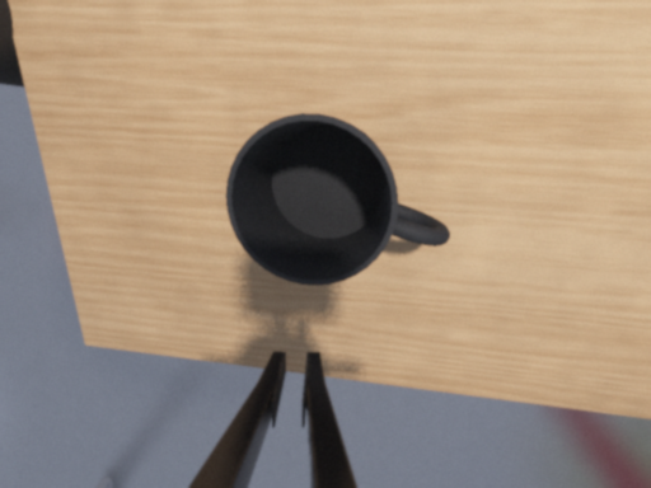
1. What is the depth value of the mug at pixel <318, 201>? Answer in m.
0.232 metres
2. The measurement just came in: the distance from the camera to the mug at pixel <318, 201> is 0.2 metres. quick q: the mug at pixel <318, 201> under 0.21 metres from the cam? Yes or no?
yes
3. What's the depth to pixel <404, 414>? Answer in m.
1.076 metres
